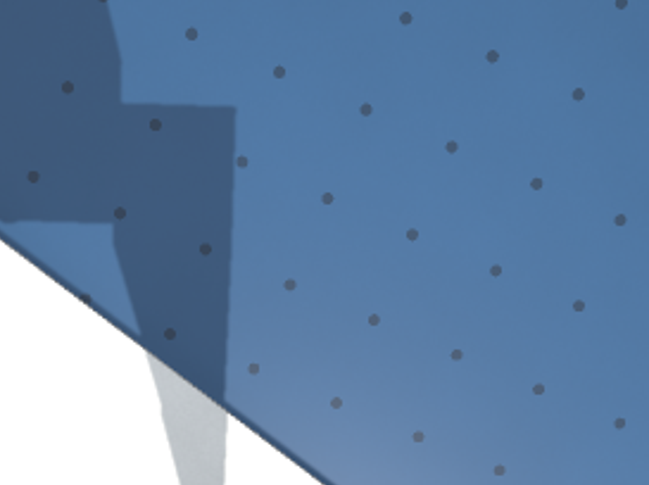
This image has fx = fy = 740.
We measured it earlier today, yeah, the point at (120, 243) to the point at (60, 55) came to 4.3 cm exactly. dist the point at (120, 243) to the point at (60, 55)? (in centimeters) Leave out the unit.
4.3
